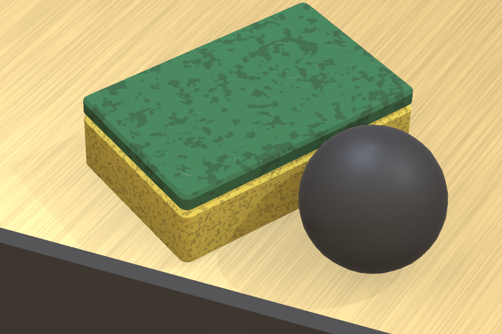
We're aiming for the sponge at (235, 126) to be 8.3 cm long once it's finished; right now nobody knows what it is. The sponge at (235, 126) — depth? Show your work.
Actual span ≈ 9.1 cm
Edges: (113, 191), (377, 60)
Span in pixels = √((377 - 113)² + (191 - 60)²) = 295 px
Focal length ≈ 1800 px
Depth = focal length × actual span / span in pixels = 1800 × 9.1 / 295 = 55.5 cm
